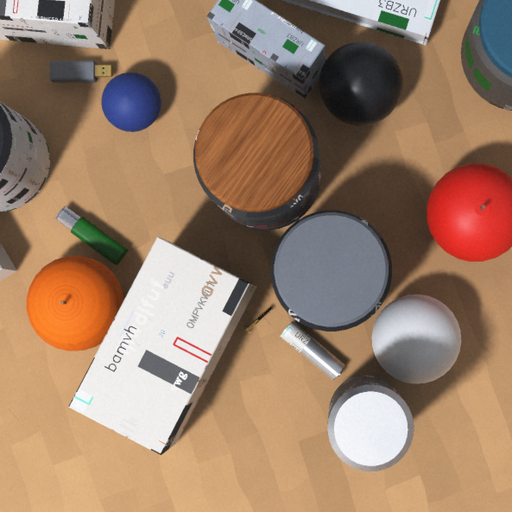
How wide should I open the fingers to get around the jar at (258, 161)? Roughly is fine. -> Somewhere near 8cm.
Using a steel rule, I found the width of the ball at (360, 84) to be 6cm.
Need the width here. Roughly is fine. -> The stated value is 6cm.
